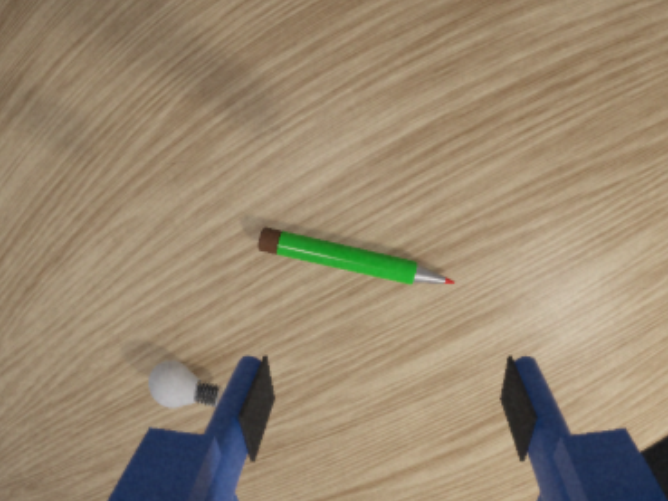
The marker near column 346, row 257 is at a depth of 238 millimeters.
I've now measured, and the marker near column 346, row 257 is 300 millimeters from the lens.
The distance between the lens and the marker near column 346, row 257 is 300 millimeters.
